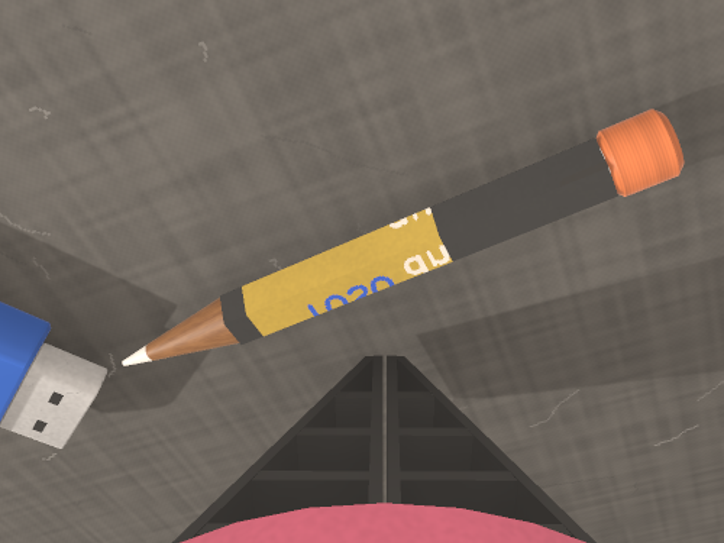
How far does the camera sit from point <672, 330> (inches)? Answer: 4.7 in from the camera.
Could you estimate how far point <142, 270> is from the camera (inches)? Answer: Depth: 4.4 in.
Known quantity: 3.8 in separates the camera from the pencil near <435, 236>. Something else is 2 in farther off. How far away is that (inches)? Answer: It works out to 5.8 in.
